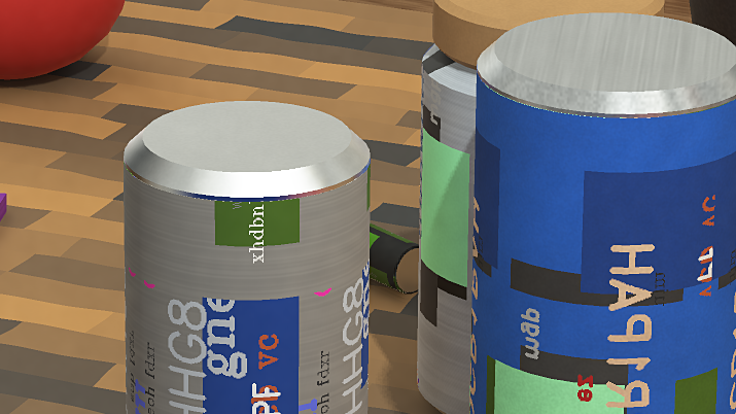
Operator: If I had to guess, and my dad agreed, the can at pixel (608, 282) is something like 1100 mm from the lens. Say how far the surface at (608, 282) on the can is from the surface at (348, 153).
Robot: Somewhere around 108 mm.
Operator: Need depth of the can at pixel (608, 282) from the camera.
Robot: About 971 mm from the camera.
